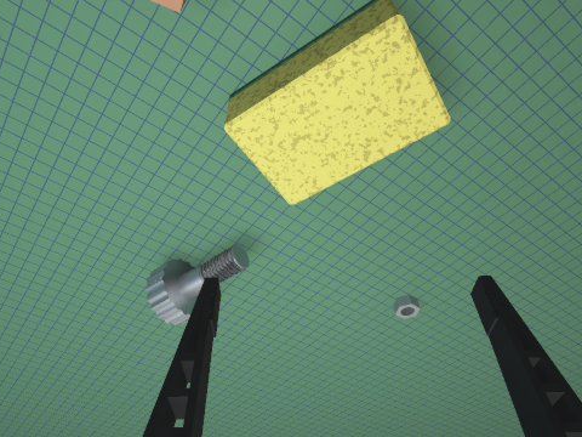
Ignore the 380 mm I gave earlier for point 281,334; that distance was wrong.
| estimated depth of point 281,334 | 428 mm. |
